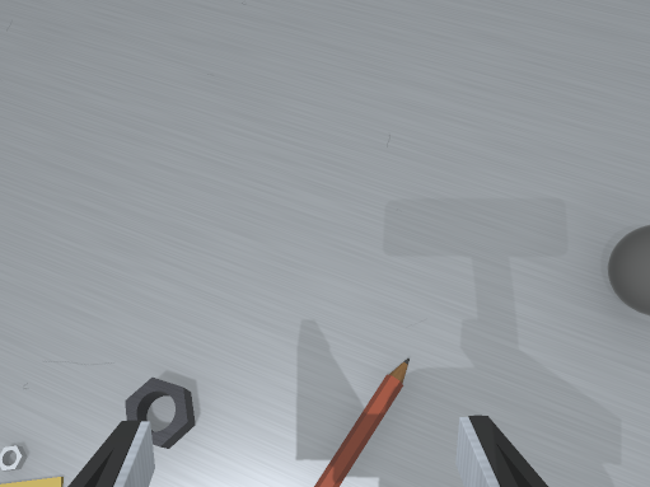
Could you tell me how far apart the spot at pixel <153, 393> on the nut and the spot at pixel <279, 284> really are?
0.075 m

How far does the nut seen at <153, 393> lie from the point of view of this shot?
0.257 m

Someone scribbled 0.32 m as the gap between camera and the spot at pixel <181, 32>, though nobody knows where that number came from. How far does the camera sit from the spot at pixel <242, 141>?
0.317 m

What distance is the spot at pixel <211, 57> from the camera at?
0.34 m

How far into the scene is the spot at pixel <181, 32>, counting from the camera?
0.348 m

